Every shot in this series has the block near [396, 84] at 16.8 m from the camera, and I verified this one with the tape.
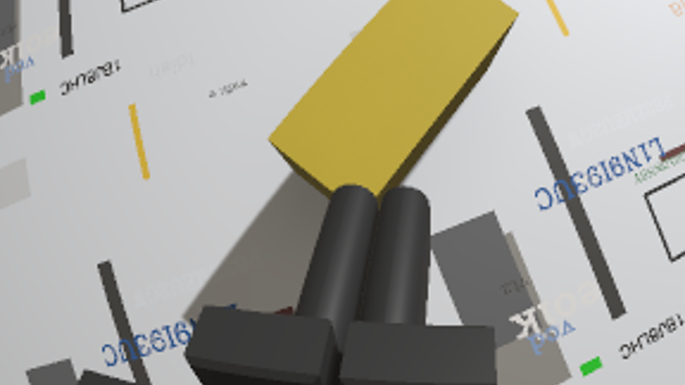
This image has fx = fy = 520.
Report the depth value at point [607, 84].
approximately 22.2 centimetres
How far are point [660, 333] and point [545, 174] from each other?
approximately 9.6 centimetres
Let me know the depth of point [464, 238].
approximately 21.6 centimetres
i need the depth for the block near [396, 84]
That 16.8 m doesn't fit this picture. I'd estimate 16.8 centimetres.
